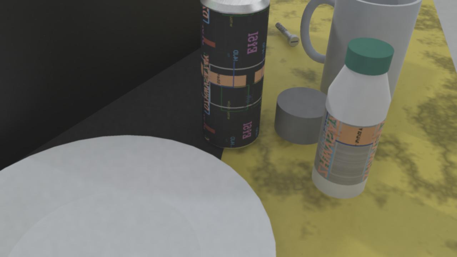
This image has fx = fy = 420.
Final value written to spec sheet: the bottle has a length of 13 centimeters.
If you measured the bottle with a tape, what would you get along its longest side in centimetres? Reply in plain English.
The stated value is 13 cm.
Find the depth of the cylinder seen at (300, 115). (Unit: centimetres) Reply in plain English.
Depth: 38.7 cm.
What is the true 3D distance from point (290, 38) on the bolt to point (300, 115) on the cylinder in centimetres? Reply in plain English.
Straight line: 20.1 cm.
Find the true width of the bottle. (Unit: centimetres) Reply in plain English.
4.4 cm
